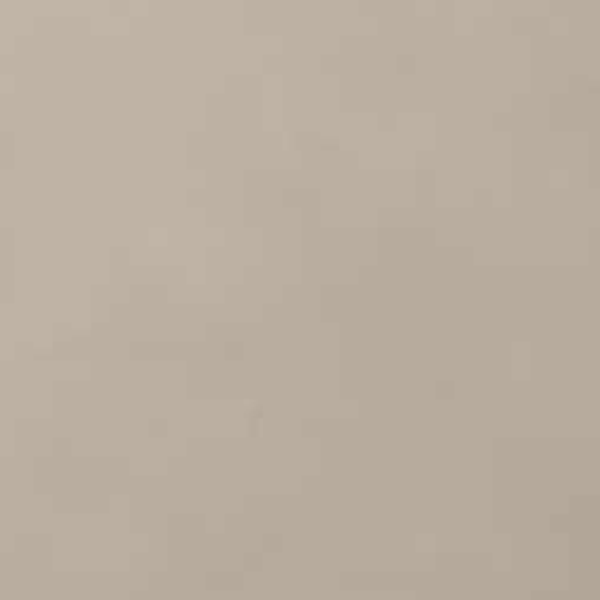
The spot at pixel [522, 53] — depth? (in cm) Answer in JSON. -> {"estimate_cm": 20.2}
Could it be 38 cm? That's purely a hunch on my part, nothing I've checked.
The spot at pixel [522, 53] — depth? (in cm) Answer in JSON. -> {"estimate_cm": 20.2}
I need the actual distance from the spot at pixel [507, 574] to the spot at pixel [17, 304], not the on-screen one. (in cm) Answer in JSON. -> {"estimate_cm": 12.7}
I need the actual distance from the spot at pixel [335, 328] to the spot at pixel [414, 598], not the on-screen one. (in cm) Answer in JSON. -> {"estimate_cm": 6.3}
